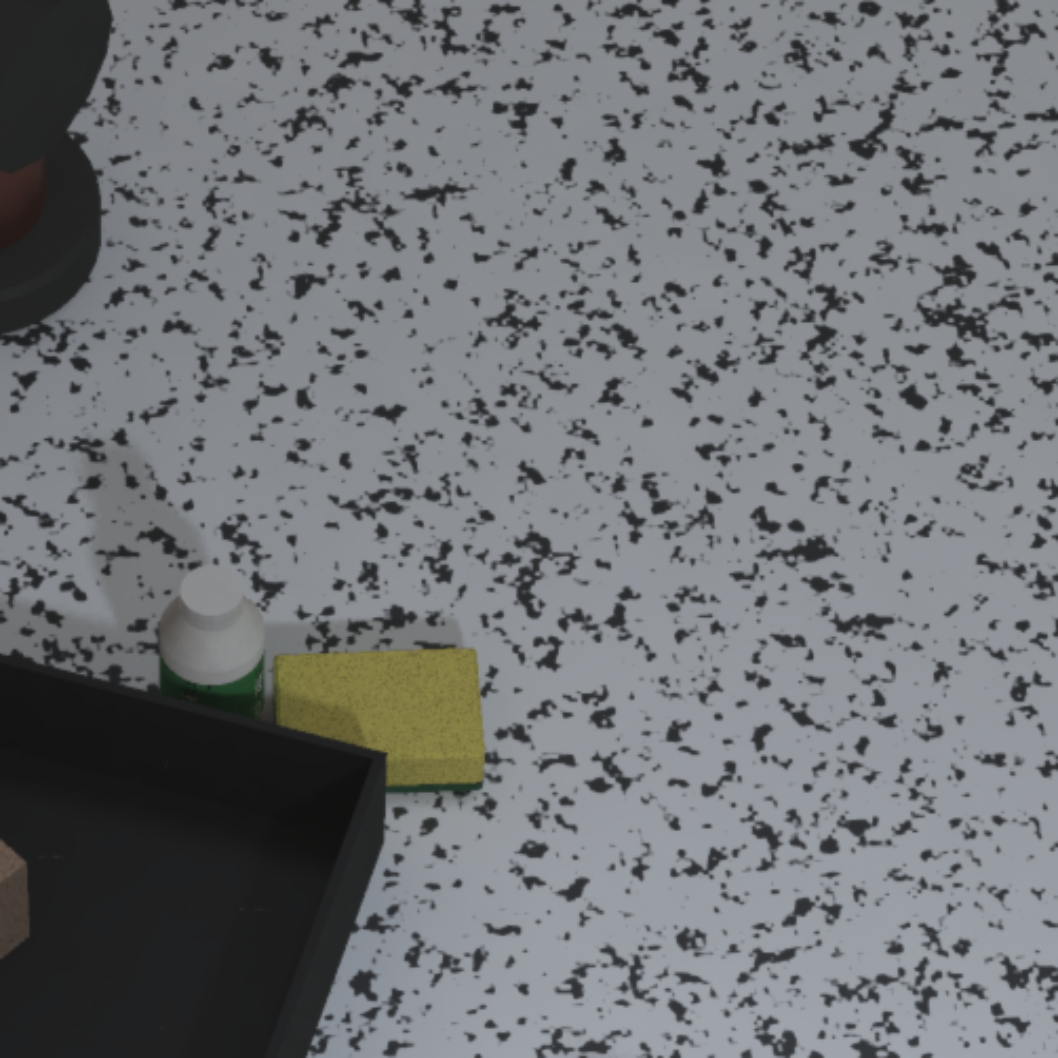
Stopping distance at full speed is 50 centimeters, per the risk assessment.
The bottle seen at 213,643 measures 5 centimeters across.
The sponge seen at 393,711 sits 327 centimeters from the camera.
